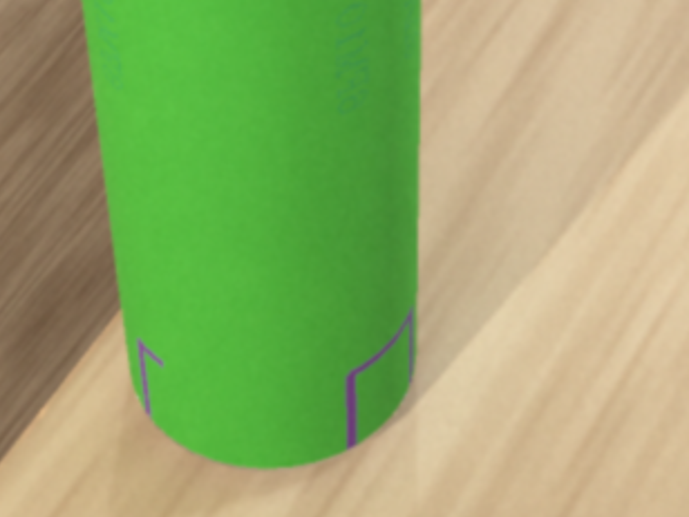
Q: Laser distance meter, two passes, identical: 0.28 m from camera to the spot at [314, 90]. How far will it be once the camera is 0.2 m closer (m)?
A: That comes to 0.08 m.
